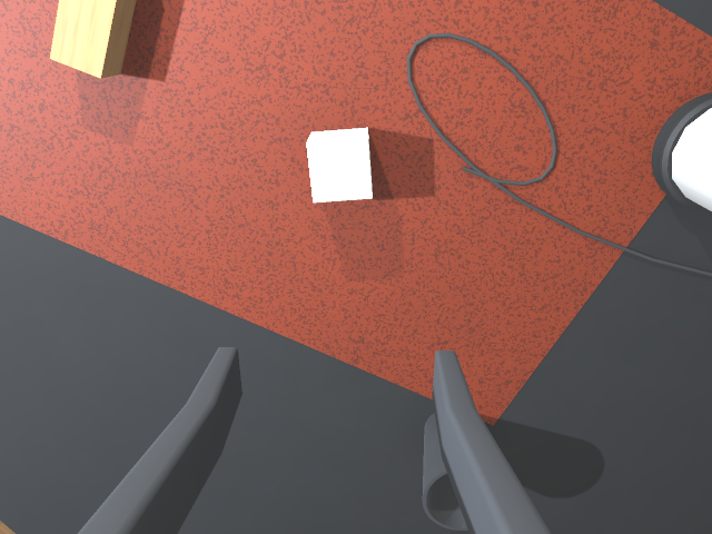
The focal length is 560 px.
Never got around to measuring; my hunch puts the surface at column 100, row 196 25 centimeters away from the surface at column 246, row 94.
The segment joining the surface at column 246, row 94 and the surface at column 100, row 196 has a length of 15 centimeters.
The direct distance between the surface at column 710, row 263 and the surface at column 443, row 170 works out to 25 centimeters.
